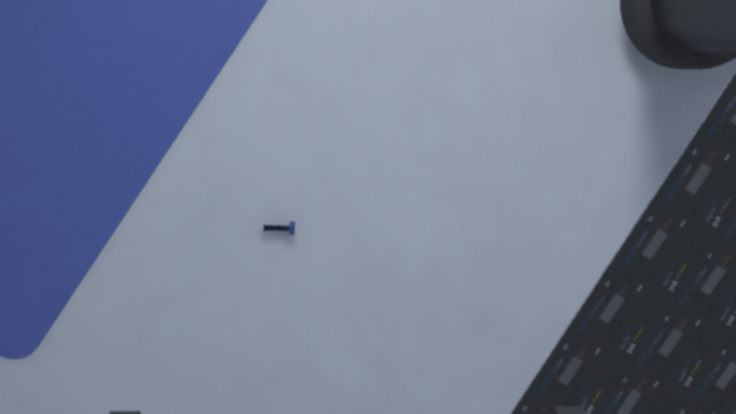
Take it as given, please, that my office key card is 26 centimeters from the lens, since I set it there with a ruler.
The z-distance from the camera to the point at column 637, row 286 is 151.8 centimeters.
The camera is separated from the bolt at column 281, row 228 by 44.5 centimeters.
